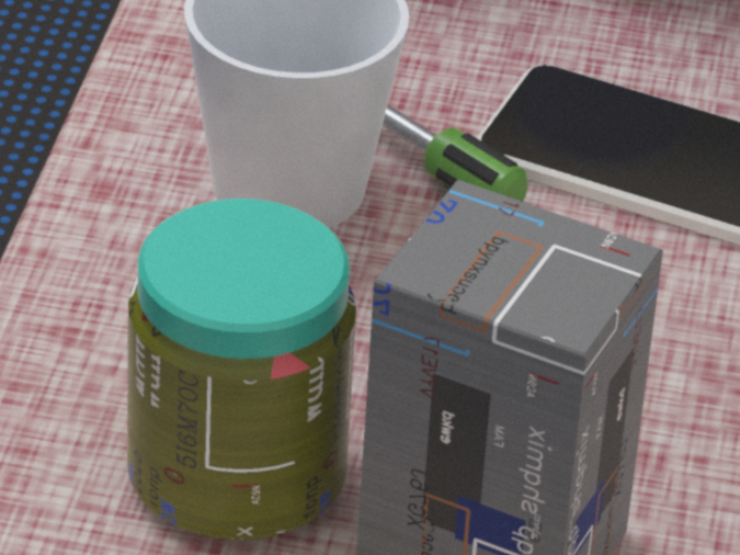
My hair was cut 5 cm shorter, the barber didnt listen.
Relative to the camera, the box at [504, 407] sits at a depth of 111 cm.
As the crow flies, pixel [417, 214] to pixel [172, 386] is 21 cm.
